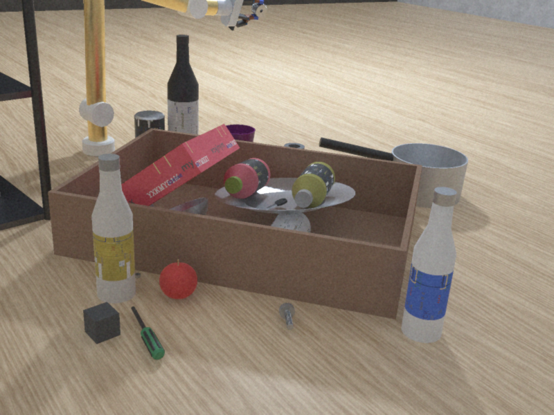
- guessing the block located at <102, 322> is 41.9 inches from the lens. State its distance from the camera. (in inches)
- Approx. 35.3 inches.
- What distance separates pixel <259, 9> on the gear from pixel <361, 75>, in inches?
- Approx. 36.2 inches.
